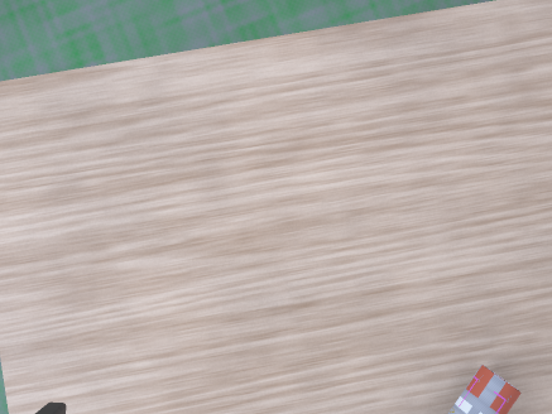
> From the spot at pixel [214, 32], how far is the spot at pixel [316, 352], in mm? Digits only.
140
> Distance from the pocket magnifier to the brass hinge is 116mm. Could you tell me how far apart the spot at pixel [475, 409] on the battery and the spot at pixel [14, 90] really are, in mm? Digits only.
225
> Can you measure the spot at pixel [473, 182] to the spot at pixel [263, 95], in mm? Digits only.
95
